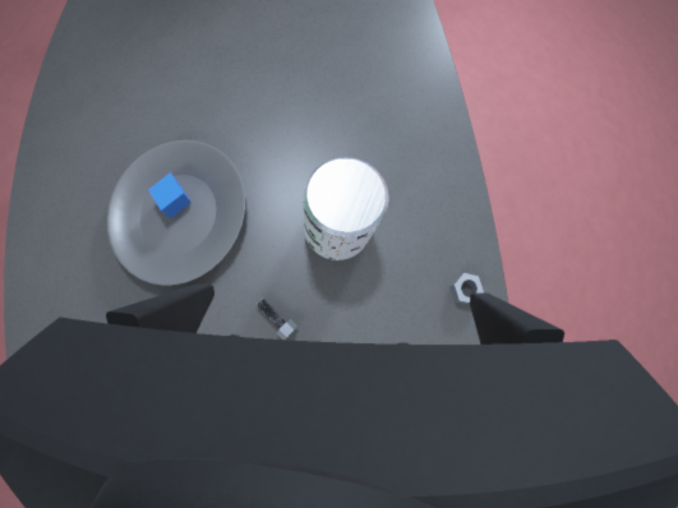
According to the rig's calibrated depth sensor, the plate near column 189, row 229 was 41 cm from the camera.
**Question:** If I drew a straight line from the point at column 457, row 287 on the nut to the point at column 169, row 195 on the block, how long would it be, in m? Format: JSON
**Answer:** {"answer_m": 0.332}

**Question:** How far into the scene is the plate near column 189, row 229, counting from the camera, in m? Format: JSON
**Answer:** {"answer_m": 0.41}

